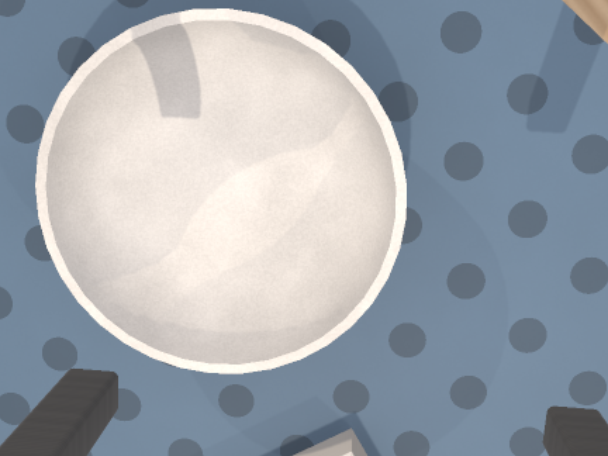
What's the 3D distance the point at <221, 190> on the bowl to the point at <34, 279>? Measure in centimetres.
roughly 7.2 centimeters

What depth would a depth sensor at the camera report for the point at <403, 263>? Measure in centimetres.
roughly 23.1 centimeters

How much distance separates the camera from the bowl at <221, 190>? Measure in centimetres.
roughly 22.4 centimeters

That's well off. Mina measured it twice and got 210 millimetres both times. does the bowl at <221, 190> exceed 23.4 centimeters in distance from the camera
no

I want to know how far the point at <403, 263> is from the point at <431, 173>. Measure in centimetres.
roughly 2.9 centimeters

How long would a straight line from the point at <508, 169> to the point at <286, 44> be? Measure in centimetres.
roughly 7.5 centimeters

